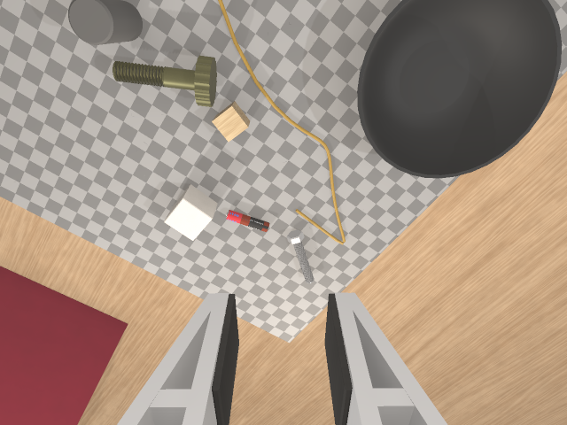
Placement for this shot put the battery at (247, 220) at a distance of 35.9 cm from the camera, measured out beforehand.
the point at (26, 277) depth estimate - 124.5 cm.
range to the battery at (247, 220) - 35.9 cm.
